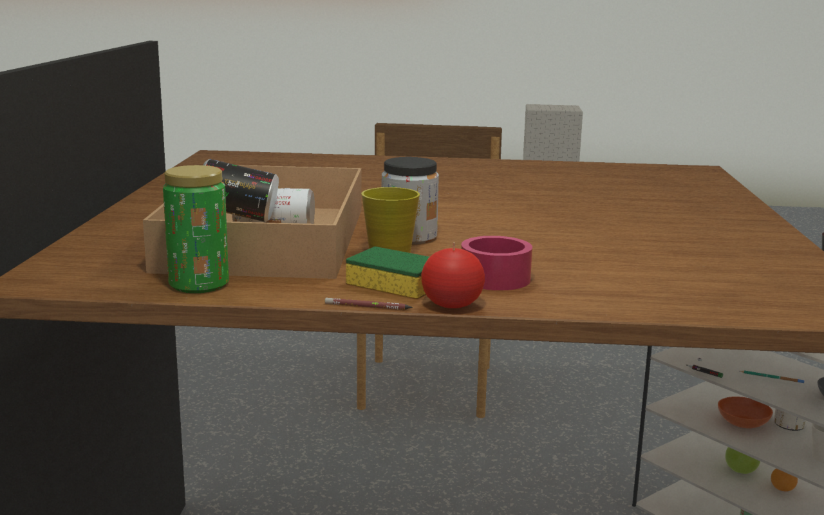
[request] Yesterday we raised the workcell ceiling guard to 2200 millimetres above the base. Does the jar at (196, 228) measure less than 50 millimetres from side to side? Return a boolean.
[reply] False
